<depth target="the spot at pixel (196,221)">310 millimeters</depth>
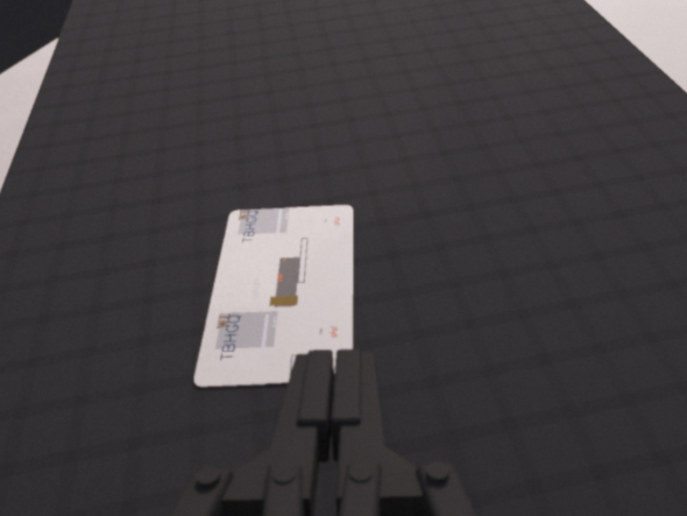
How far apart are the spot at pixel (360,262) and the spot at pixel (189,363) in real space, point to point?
93 millimeters

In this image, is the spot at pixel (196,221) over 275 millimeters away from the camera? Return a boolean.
true

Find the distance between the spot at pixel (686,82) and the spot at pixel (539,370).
It comes to 258 millimeters.

